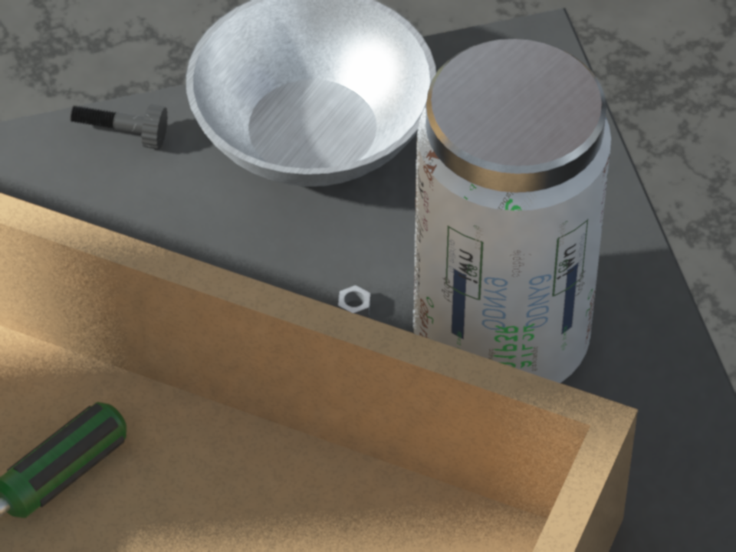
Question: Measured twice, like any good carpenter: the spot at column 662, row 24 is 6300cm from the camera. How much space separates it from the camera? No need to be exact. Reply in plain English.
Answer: It looks closer to 226cm, so I'd double-check that 6300cm.

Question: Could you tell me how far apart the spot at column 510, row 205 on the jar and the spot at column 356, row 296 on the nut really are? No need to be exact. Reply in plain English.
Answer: ~15cm

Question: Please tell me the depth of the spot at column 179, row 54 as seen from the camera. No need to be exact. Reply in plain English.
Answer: I'd say 224cm.

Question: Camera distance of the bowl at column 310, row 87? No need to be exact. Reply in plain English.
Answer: I'd say 122cm.

